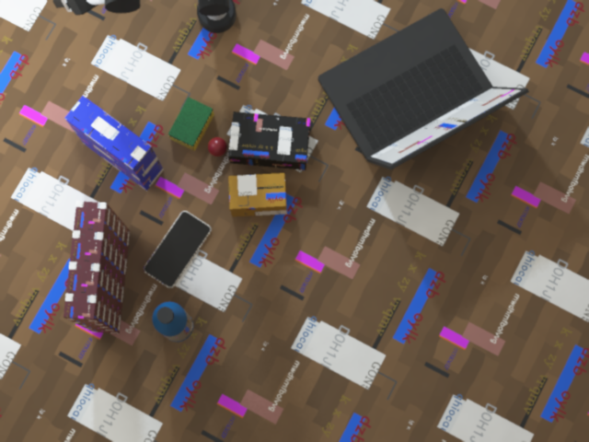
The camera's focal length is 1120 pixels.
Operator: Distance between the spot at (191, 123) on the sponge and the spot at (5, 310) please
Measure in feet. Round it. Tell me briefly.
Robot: Around 2 ft, point to point.
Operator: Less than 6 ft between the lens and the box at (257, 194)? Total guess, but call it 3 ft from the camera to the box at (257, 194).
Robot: No.
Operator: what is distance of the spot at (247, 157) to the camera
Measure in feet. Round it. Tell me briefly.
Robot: Its depth is about 7 ft.
